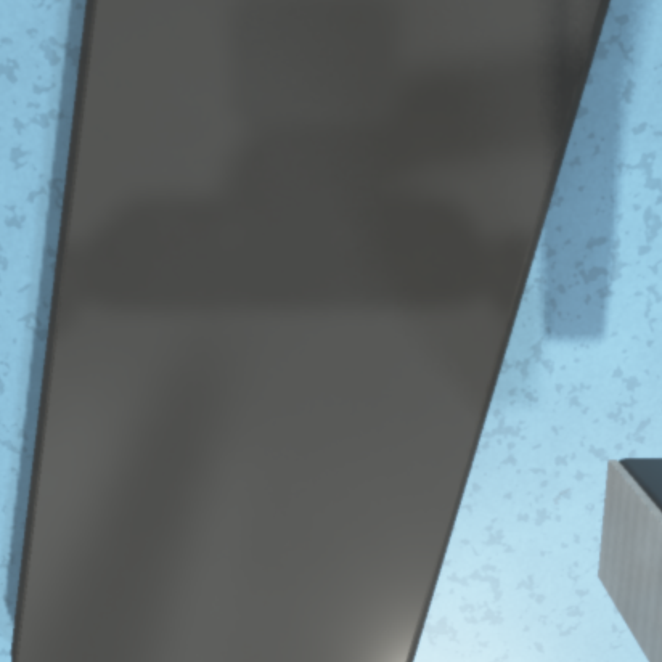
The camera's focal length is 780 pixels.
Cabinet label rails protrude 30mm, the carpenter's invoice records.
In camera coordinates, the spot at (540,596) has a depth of 149mm.
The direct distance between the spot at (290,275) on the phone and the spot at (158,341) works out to 23mm.
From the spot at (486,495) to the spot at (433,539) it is 14mm.
